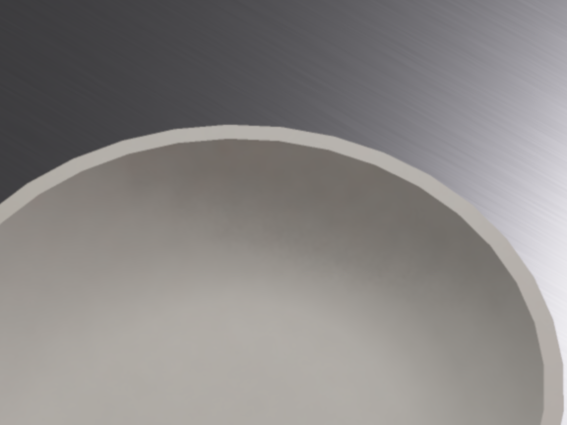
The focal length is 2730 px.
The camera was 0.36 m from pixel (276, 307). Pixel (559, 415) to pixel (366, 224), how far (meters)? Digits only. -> 0.043
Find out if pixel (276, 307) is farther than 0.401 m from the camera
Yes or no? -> No.
